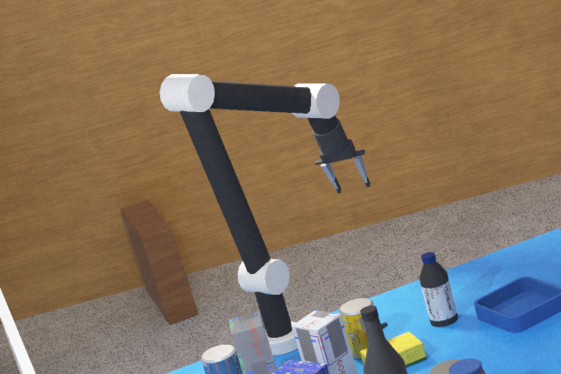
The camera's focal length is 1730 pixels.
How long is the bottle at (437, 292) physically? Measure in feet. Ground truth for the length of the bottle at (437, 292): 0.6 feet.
0.6 feet

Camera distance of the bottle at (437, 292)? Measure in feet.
13.3 feet

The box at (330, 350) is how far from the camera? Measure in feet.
12.4 feet

